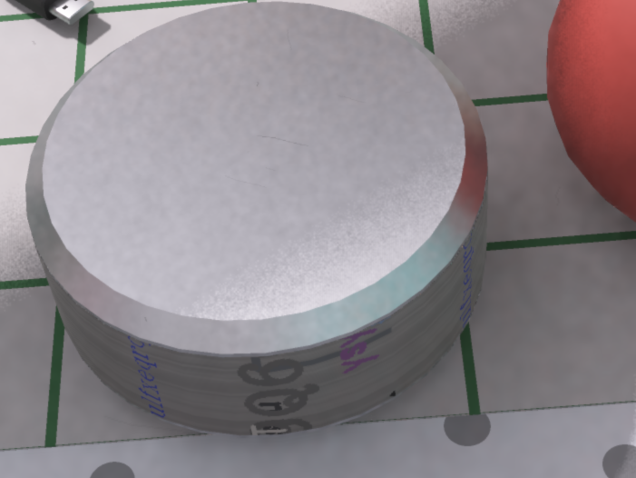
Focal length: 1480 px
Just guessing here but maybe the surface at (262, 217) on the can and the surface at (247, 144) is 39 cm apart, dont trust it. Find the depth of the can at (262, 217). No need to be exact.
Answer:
Around 26 cm.
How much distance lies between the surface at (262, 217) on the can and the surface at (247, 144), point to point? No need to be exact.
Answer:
approx 2 cm
